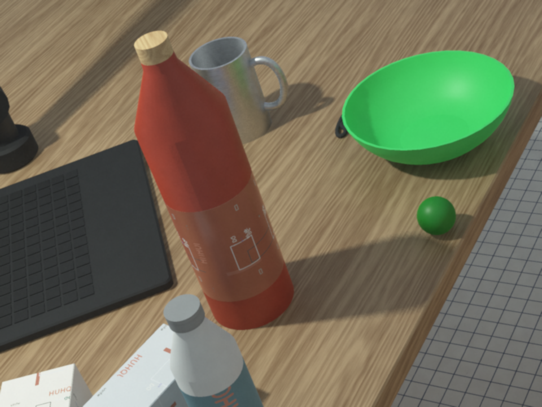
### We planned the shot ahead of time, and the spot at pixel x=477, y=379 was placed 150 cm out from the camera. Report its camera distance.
150 cm

